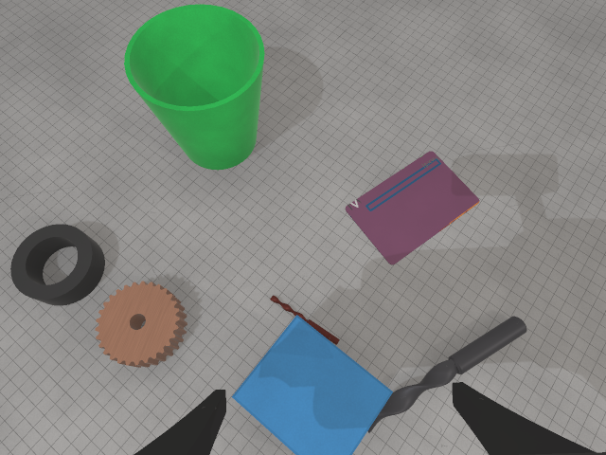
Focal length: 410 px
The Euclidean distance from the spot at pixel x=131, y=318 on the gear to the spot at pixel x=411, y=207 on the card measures 7.9 inches.
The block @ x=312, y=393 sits 7.6 inches from the camera.
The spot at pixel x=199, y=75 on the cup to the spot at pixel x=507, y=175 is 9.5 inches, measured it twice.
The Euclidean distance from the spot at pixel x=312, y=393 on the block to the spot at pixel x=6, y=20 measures 16.1 inches.
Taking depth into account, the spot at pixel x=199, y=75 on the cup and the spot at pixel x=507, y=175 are 9.5 inches apart.
